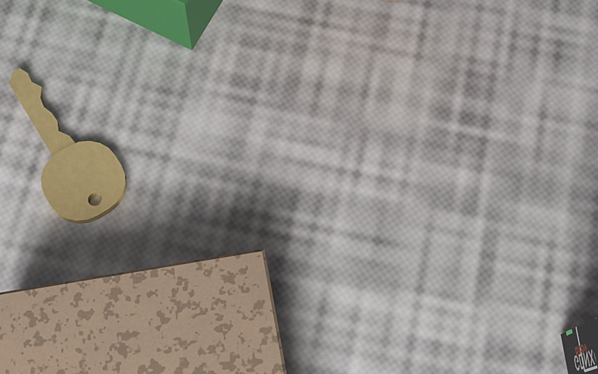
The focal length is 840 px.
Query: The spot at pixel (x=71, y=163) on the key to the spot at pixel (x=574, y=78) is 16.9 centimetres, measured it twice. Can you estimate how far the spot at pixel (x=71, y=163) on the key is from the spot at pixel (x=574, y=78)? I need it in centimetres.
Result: The answer is 16.9 centimetres.
